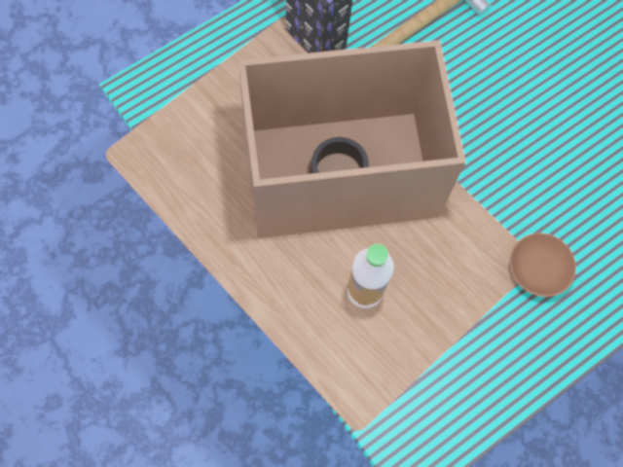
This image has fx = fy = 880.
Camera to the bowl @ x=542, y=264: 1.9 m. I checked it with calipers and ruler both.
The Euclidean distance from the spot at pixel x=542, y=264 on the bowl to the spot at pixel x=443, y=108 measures 0.43 m.
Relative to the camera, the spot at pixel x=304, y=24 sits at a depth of 1.97 m.
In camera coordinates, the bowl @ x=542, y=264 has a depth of 1.9 m.
